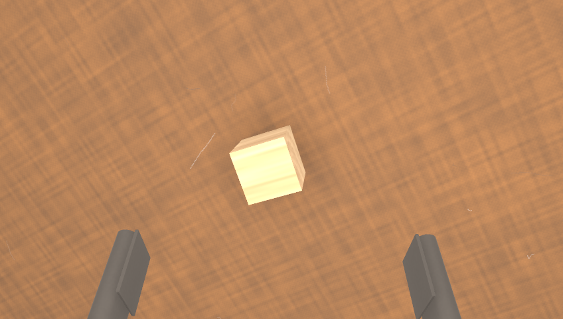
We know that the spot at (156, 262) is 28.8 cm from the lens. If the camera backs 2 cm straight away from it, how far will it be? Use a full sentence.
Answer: That comes to 30.8 cm.
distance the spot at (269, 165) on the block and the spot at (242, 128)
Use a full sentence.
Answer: Measured point to point, the spot at (269, 165) on the block and the spot at (242, 128) are 4.2 cm apart.
